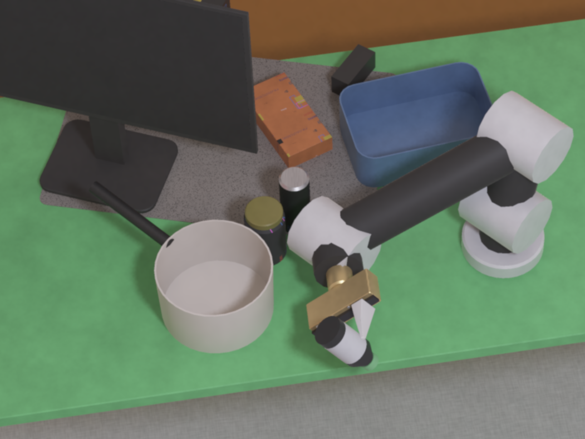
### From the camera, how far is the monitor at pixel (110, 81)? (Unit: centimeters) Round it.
372 cm

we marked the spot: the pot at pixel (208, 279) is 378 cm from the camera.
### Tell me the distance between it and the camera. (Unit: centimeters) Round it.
378 cm

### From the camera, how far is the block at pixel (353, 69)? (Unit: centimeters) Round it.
400 cm

